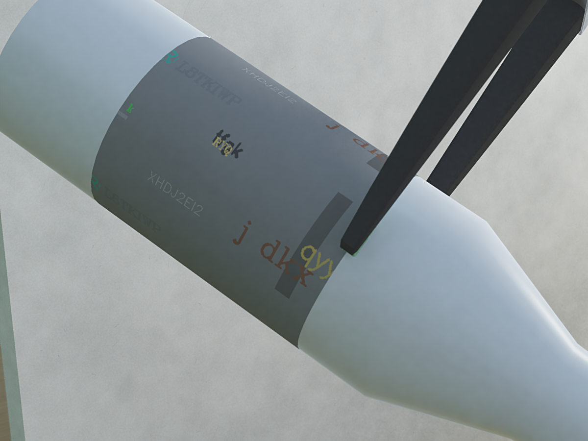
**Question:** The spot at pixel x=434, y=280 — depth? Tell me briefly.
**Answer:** It's 29 centimetres away.

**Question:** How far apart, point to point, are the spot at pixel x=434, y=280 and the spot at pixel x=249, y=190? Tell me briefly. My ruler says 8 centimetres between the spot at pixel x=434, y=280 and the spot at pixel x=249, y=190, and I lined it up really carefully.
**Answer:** Straight line: 8 centimetres.

